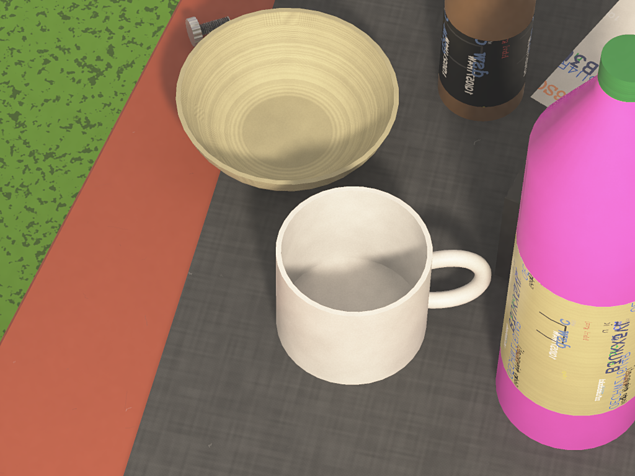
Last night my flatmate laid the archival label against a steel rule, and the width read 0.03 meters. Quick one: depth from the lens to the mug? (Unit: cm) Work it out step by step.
Real span: about 11.5 cm
Opposite edges: (284, 349), (421, 219)
Span in pixels = sqrt((421 - 284)^2 + (349 - 219)^2) = 189 px
Focal length: about 2400 px
Distance = focal length * real span / span in pixels = 2400 * 11.5 / 189 = 146.0 cm
